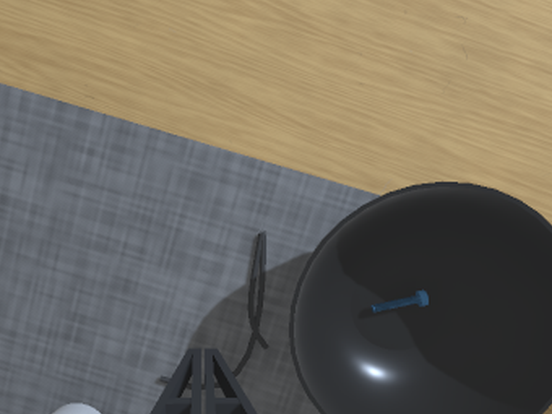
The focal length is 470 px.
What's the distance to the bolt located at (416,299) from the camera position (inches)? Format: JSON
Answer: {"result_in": 14}
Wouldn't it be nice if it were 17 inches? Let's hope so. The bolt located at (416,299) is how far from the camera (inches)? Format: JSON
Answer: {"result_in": 14}
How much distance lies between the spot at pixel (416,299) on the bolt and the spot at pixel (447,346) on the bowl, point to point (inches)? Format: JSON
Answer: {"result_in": 2}
